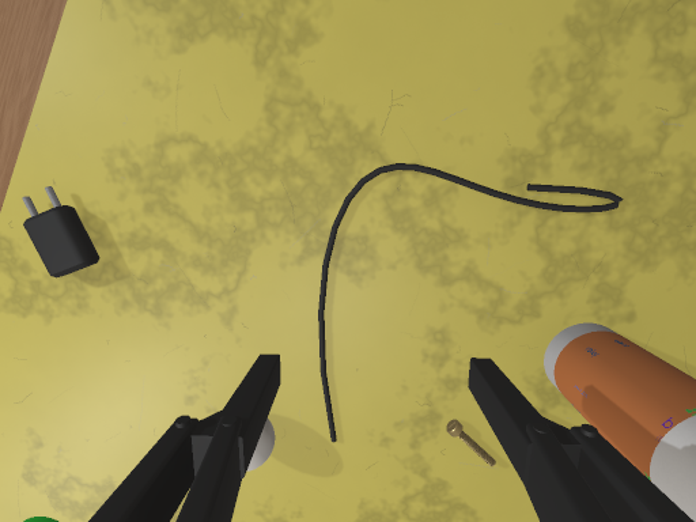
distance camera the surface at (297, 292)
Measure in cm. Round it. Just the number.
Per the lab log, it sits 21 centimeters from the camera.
21
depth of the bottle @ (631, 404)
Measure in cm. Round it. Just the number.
14
